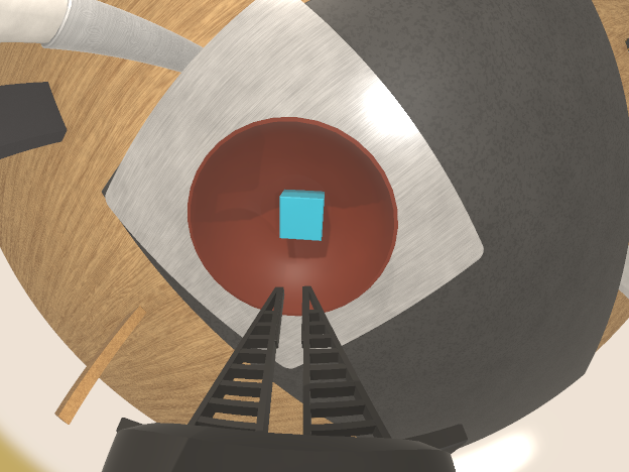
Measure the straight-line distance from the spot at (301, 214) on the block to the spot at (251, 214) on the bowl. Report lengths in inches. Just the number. 2.2
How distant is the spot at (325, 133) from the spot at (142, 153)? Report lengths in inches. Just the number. 7.8
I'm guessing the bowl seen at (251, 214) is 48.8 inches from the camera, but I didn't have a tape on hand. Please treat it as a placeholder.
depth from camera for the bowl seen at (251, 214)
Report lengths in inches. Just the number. 9.2
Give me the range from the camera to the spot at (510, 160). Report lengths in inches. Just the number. 7.8
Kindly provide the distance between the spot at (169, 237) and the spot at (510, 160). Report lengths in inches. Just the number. 15.2
